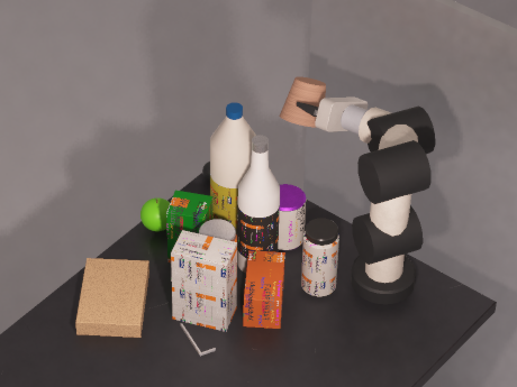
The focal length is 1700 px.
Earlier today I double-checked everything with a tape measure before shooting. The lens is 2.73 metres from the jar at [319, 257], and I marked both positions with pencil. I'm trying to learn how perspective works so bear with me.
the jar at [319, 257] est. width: 0.06 metres
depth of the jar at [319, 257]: 2.73 metres
